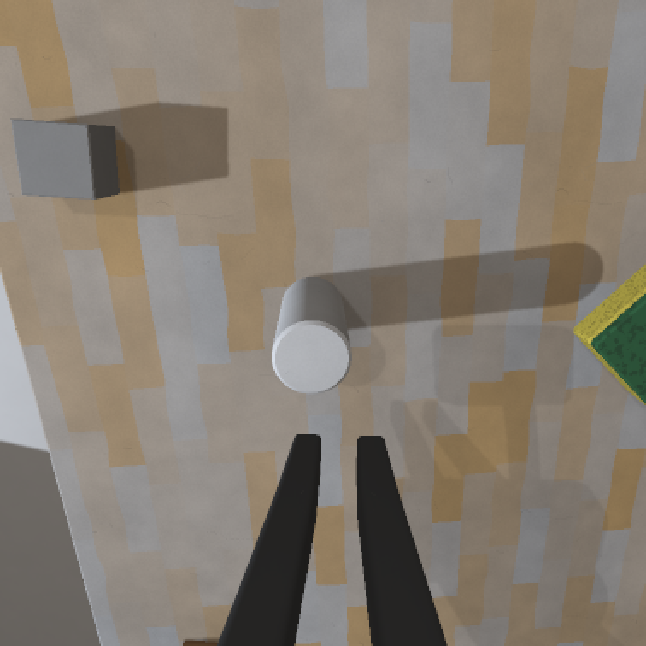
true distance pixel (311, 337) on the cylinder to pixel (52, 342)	15.7 centimetres
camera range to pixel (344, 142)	24.3 centimetres
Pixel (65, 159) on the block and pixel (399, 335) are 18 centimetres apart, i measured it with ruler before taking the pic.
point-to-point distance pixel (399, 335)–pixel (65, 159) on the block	18 centimetres
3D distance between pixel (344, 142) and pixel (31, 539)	150 centimetres
